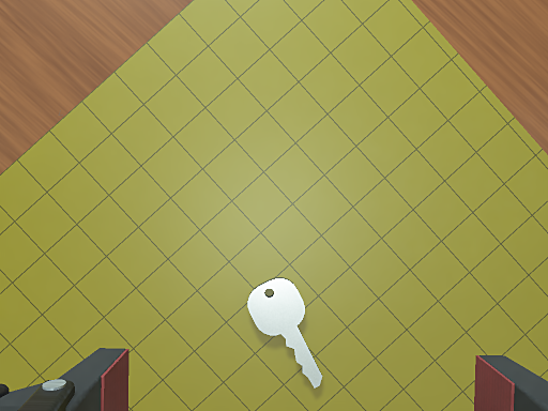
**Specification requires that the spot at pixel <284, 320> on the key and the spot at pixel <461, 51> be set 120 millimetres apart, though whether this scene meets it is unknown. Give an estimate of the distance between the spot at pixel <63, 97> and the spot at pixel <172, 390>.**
132 millimetres

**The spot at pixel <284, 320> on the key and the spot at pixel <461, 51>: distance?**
137 millimetres

